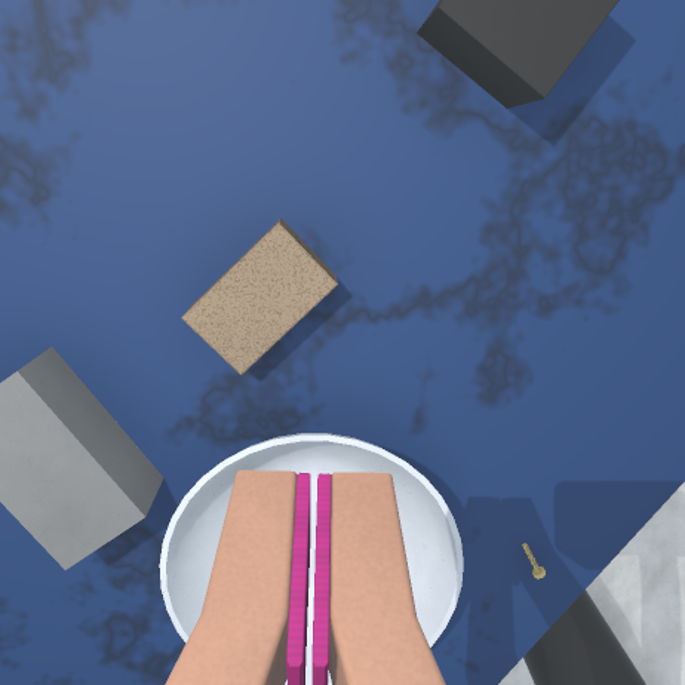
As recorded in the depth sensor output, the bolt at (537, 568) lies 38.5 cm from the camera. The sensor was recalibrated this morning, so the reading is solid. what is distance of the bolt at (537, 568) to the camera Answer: That's 38.5 cm.
